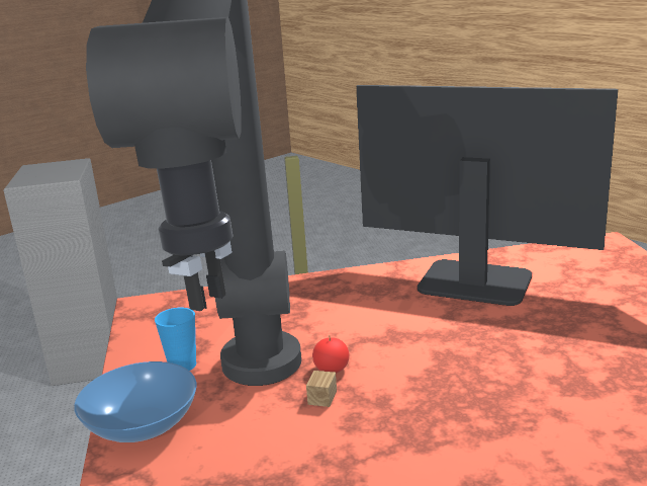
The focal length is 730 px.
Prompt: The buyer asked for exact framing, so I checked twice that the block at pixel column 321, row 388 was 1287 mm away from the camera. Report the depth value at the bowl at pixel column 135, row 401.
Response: 1338 mm

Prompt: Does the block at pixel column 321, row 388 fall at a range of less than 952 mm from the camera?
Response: no

